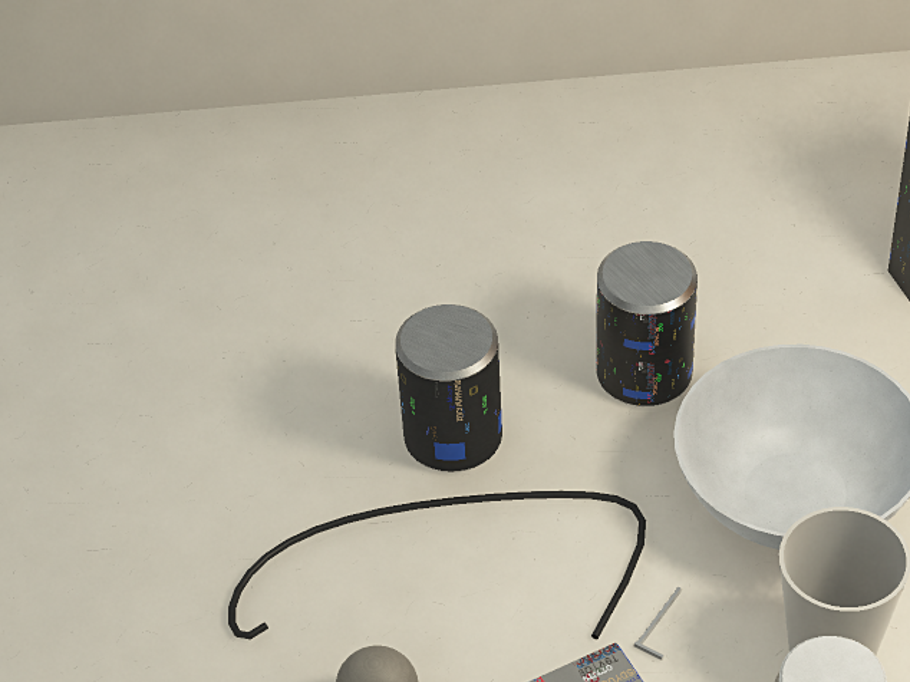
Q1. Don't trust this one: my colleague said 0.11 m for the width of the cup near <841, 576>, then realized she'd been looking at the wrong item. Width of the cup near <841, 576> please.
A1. 0.08 m.

